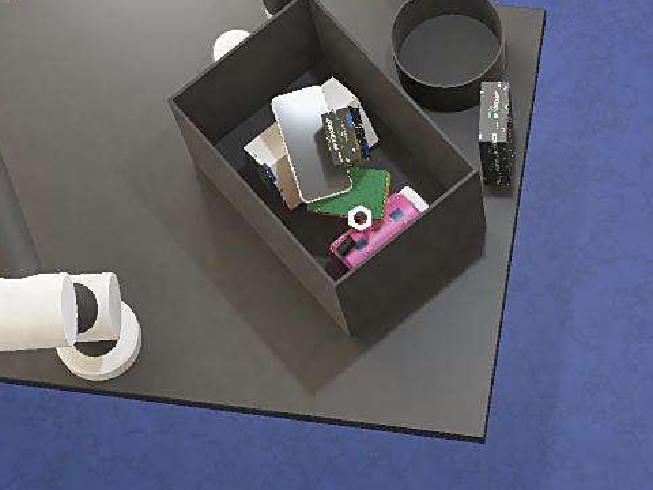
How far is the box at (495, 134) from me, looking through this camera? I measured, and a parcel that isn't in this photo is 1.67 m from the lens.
3.26 m.
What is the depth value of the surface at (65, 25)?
3.59 m.
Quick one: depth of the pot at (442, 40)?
3.5 m.
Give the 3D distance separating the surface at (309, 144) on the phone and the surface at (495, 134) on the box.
0.27 m.
